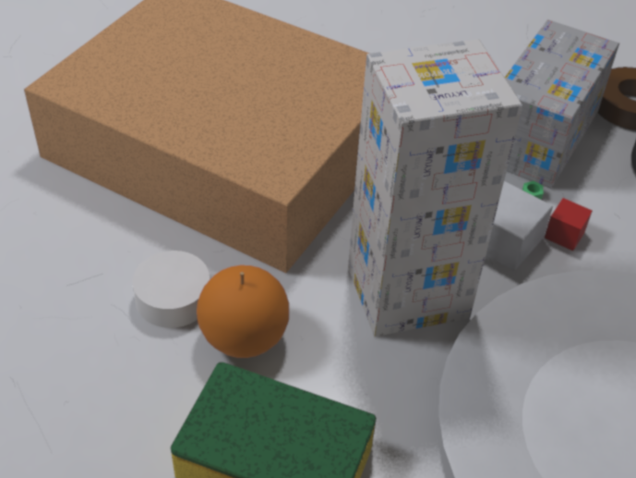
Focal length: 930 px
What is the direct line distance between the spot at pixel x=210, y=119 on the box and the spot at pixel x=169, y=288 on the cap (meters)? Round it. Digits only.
0.14

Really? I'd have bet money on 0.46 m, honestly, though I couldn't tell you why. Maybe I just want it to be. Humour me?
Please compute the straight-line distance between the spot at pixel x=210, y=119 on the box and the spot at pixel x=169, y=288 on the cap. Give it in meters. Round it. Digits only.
0.14

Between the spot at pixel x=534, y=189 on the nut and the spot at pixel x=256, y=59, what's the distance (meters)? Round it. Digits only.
0.26

